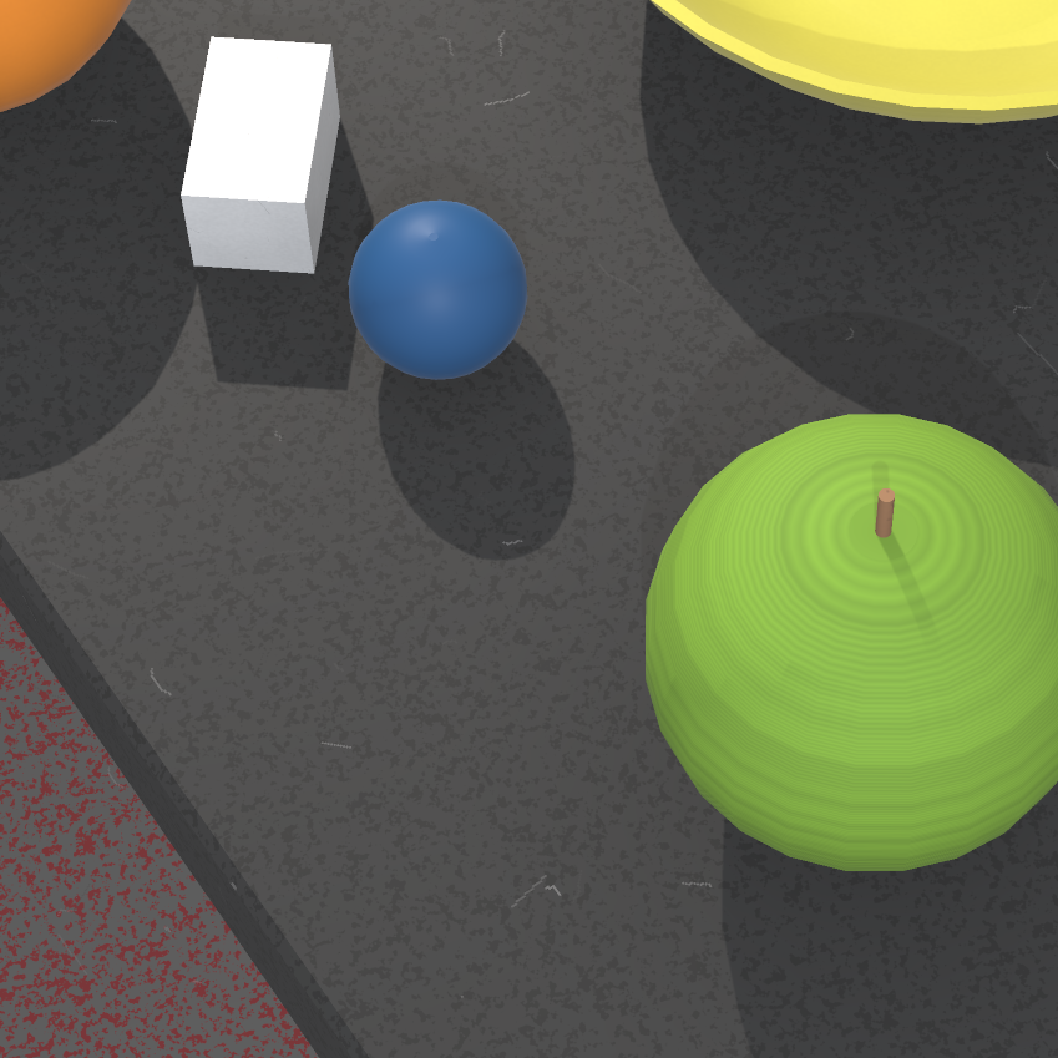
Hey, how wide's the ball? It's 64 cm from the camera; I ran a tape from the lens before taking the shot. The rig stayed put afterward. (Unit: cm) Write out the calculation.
Distance ≈ 64.0 cm (as stated)
Endpoints: (349, 290), (526, 290)
Size in the image = 526 - 349 = 177 px
Focal length ≈ 3630 px
Real size = distance × size in the image / focal length = 64.0 × 177 / 3630 = 3.1 cm
